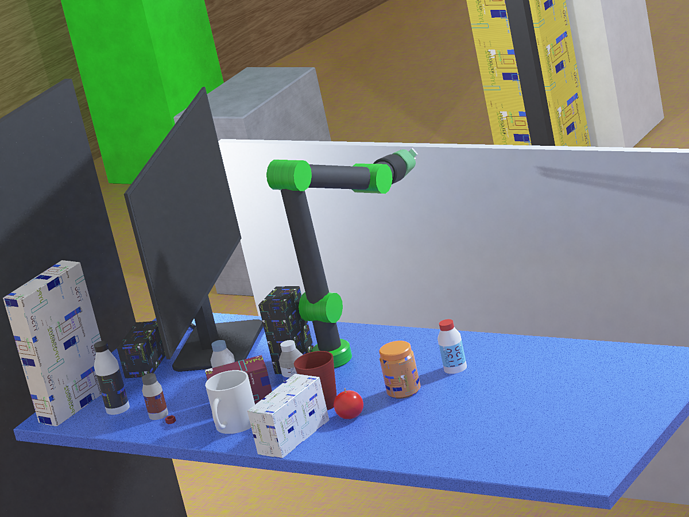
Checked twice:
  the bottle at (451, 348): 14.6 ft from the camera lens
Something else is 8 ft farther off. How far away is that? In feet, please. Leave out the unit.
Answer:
22.6
